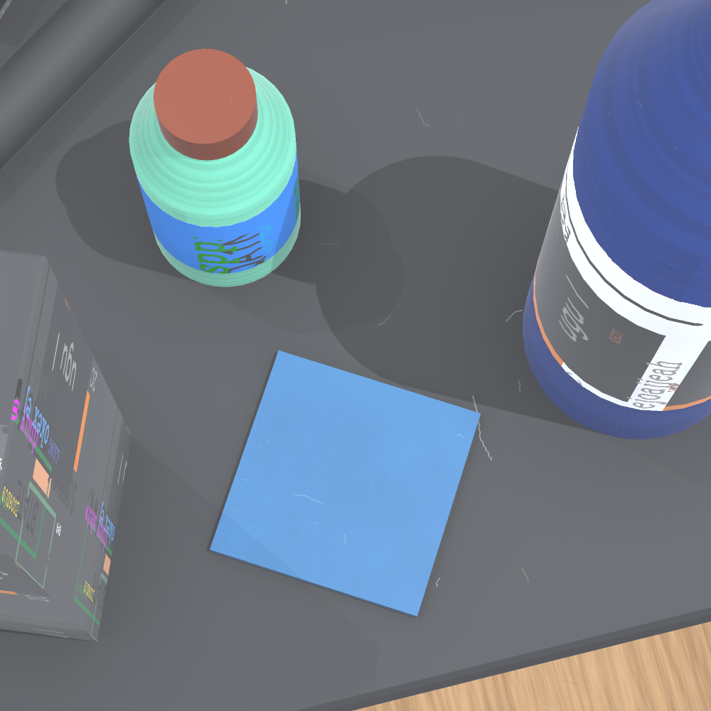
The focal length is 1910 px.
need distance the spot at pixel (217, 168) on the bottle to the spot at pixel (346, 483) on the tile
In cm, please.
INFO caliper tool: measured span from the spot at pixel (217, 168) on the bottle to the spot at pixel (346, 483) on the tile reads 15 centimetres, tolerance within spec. You said it's 15 cm.
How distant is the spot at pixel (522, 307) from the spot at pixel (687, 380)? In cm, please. I get 12.3 cm.
